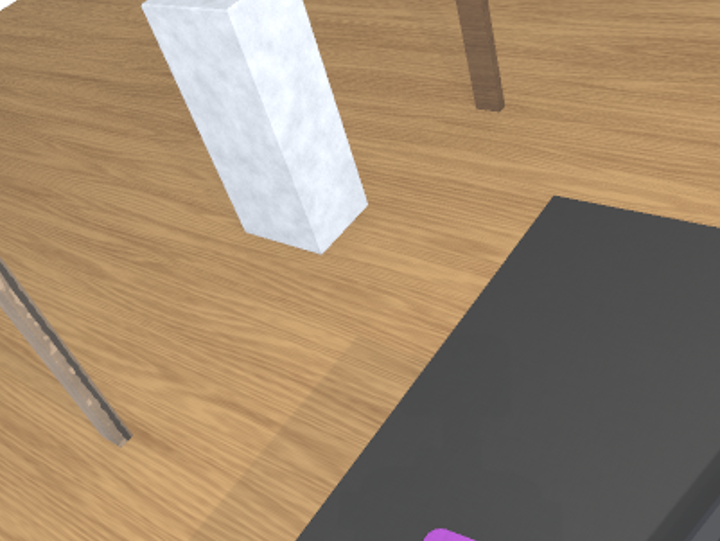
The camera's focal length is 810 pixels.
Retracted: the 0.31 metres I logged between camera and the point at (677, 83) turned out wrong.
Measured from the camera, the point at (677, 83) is 2.35 metres away.
